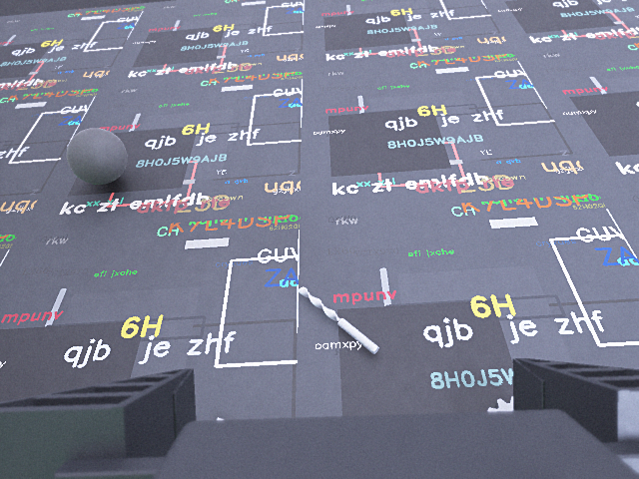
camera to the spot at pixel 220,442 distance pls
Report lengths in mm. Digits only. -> 84
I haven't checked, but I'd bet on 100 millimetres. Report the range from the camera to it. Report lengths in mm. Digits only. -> 84
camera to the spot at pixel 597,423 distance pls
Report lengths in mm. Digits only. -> 109
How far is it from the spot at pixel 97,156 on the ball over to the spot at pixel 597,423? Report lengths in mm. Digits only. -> 328
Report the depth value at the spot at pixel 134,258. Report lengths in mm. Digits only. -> 313
